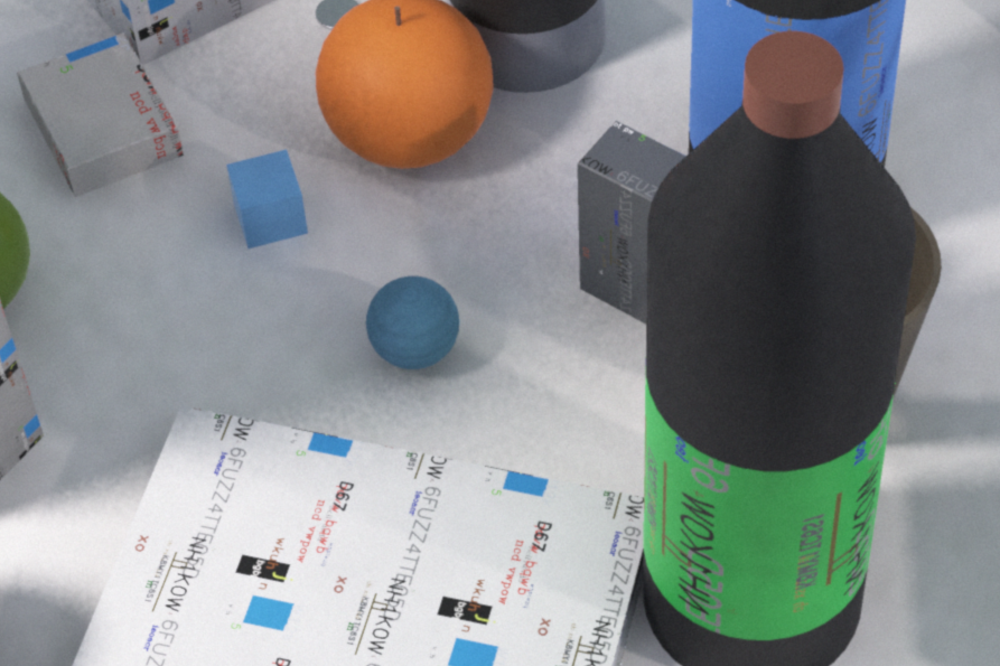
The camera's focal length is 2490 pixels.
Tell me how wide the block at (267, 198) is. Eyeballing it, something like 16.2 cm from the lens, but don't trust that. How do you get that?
Distance ≈ 109.2 cm
Edge pixels: (235, 207), (299, 190)
Size in pixels = √((299 − 235)² + (207 − 190)²) = 66 px
True size = distance × size in pixels / focal length = 109.2 × 66 / 2490 = 2.9 cm
